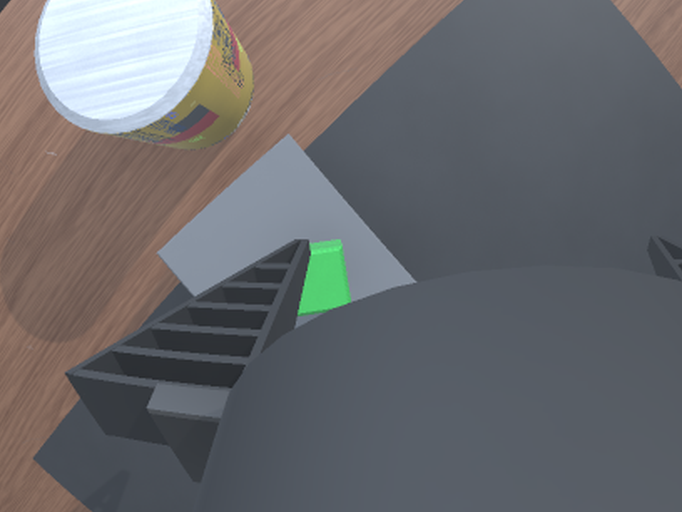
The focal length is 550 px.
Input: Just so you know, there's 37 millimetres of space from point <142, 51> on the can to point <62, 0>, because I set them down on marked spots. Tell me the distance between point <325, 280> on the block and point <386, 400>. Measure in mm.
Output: Straight line: 160 millimetres.
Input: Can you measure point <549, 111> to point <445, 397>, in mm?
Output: Straight line: 281 millimetres.
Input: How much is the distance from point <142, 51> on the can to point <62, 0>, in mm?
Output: I get 37 millimetres.
